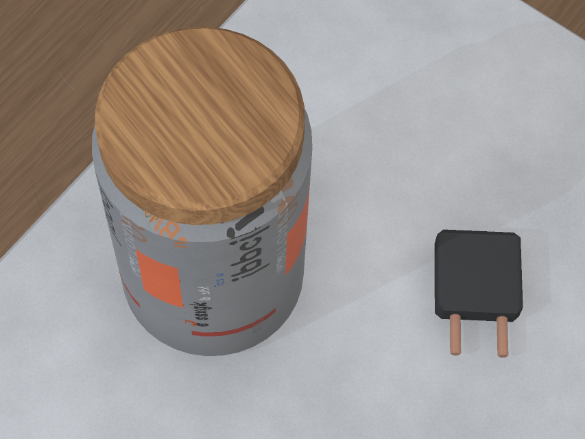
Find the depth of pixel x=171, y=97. 456 millimeters.
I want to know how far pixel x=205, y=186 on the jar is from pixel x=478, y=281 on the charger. 163 millimeters.
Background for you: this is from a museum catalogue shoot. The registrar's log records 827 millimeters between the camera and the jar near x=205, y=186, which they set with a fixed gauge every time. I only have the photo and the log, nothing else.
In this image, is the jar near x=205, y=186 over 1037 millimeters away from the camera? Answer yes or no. No.
